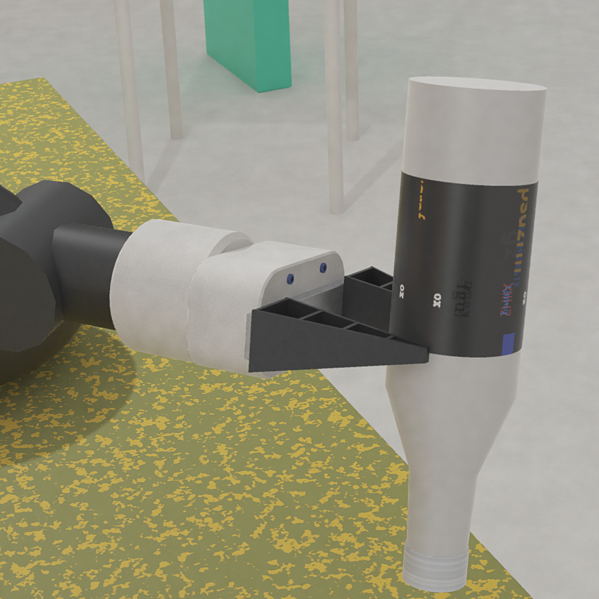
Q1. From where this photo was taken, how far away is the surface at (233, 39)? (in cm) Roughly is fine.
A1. 347 cm.

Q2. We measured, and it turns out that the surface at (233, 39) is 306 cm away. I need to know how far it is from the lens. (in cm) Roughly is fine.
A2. 306 cm.

